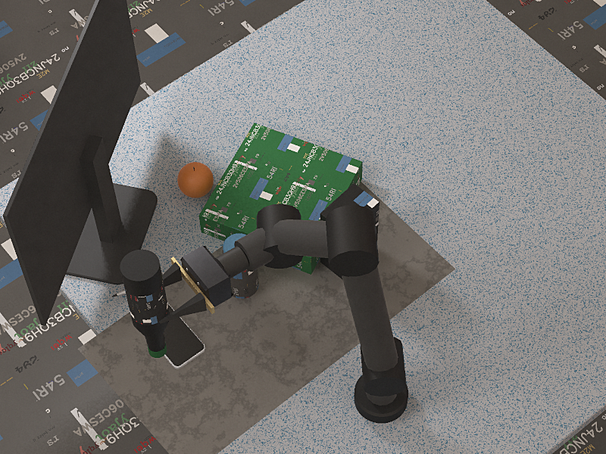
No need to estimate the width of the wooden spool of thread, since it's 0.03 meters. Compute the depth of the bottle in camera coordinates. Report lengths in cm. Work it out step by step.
Actual size ≈ 5.8 cm
Edge pixels: (128, 307), (166, 300)
Apparent size = √((166 − 128)² + (307 − 300)²) = 39 px
Focal length ≈ 1400 px
Distance from the camera = focal length × actual size ÷ apparent size = 1400 × 5.8 ÷ 39 = 208.2 cm
